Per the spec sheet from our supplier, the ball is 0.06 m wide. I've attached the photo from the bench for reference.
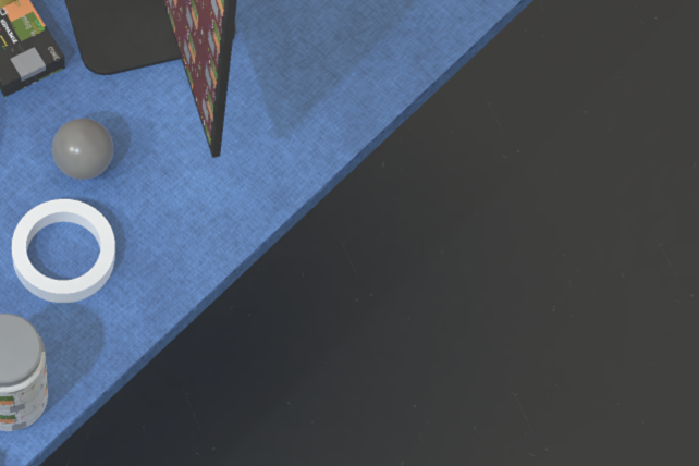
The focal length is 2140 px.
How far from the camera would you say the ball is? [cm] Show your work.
Real size ≈ 6.0 cm, as given
Edges: (52, 148), (112, 148)
Size in pixels = 112 − 52 = 60 px
Depth = focal length × real size ÷ size in pixels = 2140 × 6.0 ÷ 60 = 214.0 cm
